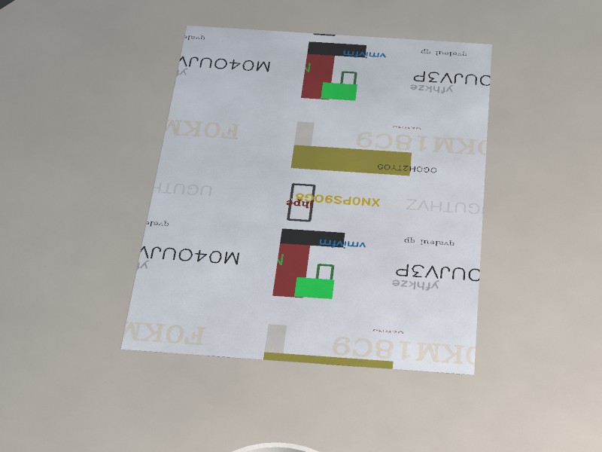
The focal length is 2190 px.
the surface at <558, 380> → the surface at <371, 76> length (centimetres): 29
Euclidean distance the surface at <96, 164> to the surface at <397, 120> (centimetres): 20
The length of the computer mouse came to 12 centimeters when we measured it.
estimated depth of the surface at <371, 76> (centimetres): 147
